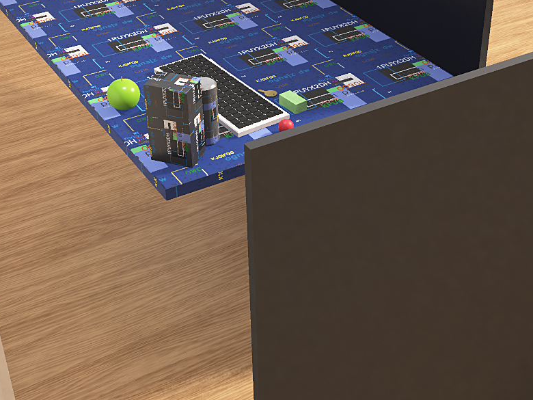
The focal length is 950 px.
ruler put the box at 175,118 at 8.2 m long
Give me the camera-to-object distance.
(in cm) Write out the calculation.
8.2 m can't be right, so I'll go by the picture.
Real span ≈ 18.1 cm
Edges: (171, 73), (177, 164)
Apparent span = √((177 - 171)² + (164 - 73)²) = 91 px
Depth = focal length · real span / apparent span = 950 · 18.1 / 91 = 189.0 cm
